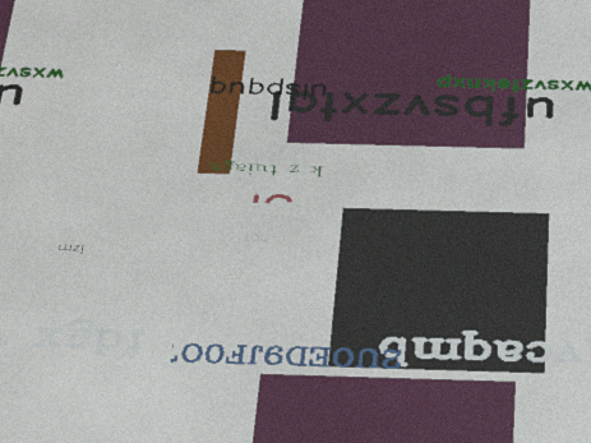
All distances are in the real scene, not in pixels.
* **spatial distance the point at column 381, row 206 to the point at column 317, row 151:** 2cm
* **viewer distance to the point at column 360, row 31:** 58.6cm
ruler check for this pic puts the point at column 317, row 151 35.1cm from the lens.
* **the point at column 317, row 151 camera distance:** 35.1cm
